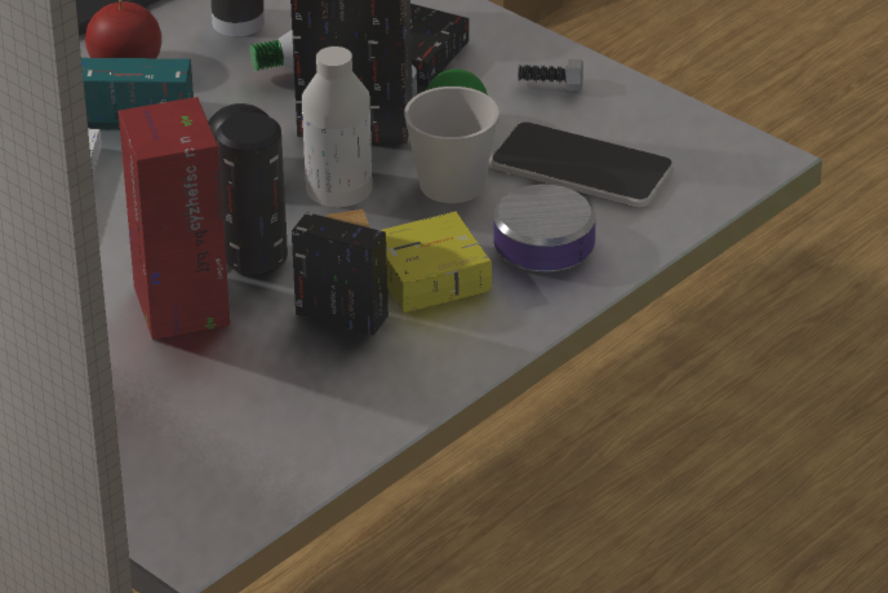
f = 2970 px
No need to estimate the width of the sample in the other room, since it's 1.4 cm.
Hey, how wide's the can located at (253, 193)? 5 cm
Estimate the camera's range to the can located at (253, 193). Looks like 243 cm.
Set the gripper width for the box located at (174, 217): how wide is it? It's about 8 cm across.
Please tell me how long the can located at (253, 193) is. 14 cm end to end.
